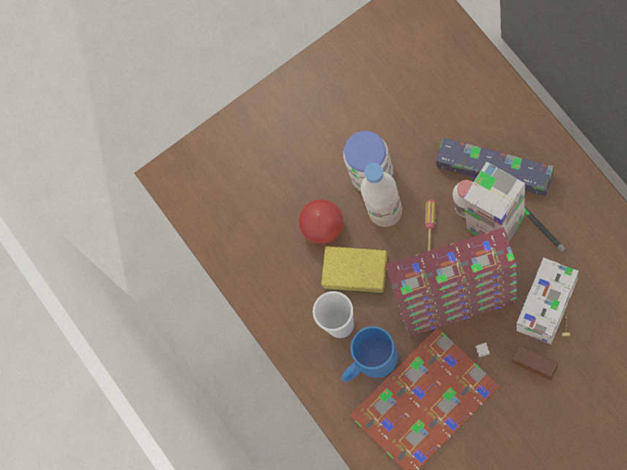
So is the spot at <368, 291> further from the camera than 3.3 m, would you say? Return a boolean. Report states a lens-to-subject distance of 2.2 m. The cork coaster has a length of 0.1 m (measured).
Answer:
false
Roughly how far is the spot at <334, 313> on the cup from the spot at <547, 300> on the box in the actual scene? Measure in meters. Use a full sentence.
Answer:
The direct distance between the spot at <334, 313> on the cup and the spot at <547, 300> on the box works out to 0.3 m.
